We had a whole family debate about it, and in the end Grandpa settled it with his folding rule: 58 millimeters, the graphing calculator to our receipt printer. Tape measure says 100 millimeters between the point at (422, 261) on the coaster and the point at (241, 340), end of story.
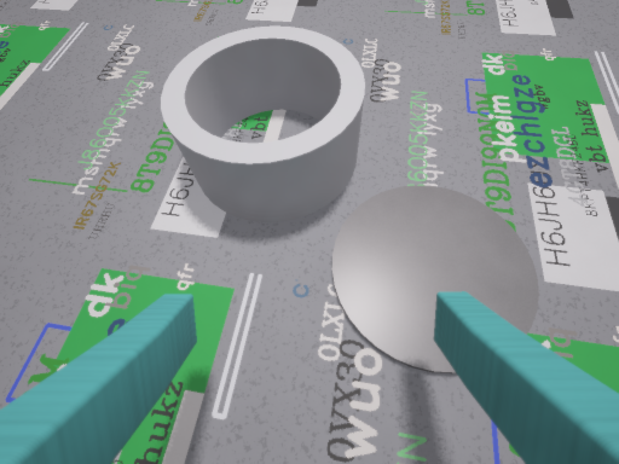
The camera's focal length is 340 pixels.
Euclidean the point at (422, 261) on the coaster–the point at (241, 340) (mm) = 100
